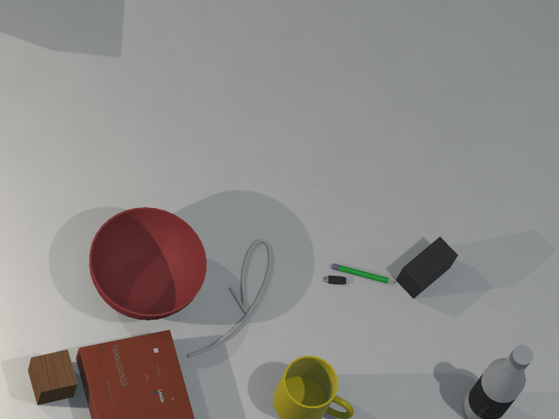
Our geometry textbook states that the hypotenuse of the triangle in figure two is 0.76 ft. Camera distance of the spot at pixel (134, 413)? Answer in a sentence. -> The depth of the spot at pixel (134, 413) is 12 ft.
